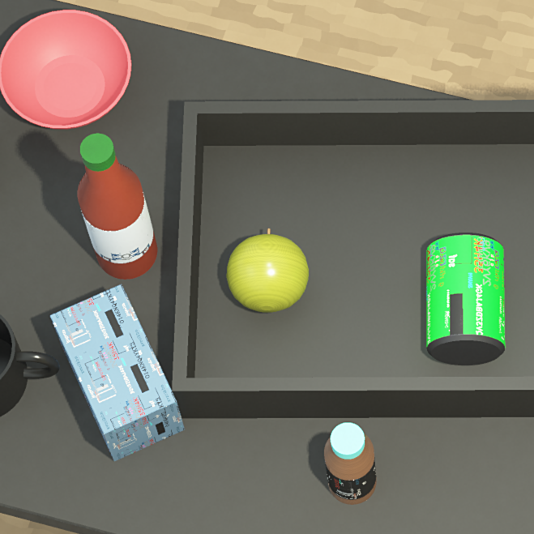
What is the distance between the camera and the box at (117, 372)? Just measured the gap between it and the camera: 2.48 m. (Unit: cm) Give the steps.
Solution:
Distance from the camera ≈ 248.0 cm (as stated)
So the depth is 248.0 cm.
